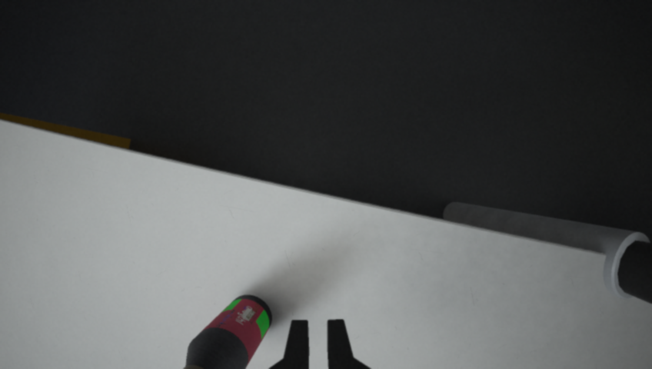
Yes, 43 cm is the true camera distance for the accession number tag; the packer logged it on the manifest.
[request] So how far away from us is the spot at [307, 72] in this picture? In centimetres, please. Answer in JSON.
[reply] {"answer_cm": 118}
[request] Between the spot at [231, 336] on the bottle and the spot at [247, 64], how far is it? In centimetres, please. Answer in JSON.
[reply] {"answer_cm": 113}
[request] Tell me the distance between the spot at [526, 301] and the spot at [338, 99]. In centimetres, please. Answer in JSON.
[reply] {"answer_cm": 97}
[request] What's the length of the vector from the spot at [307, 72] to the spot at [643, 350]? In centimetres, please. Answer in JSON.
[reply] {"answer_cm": 123}
